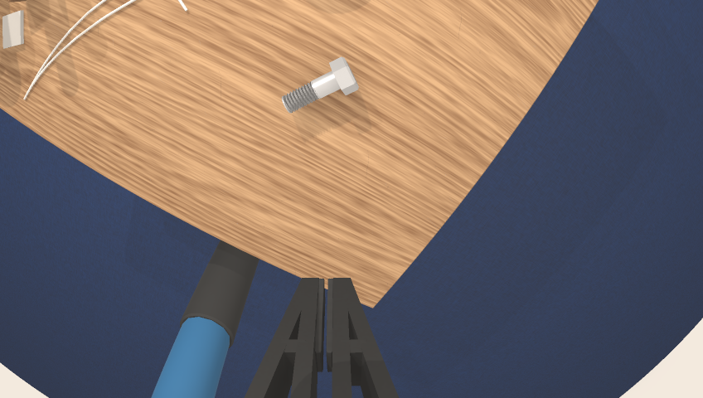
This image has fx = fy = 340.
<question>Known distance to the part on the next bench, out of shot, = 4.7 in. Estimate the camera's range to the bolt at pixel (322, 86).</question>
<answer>Roughly 12.2 in.</answer>
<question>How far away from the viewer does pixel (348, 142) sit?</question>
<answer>Roughly 14.2 in.</answer>
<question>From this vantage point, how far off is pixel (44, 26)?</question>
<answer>Roughly 10.7 in.</answer>
